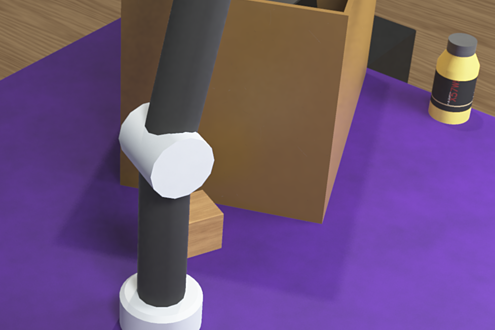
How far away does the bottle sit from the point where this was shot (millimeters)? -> About 1194 mm from the camera.
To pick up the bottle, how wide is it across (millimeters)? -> 44 mm, roughly.
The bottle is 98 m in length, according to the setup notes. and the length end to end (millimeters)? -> 98 m can't be right. It looks like about 98 mm.
